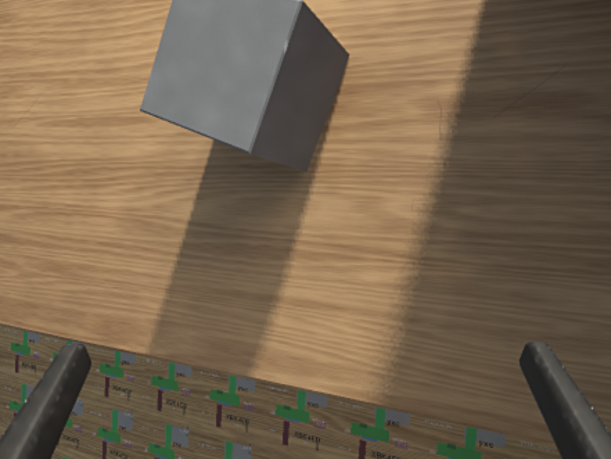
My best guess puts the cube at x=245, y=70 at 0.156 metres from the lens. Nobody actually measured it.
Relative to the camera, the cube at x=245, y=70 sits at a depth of 0.154 metres.
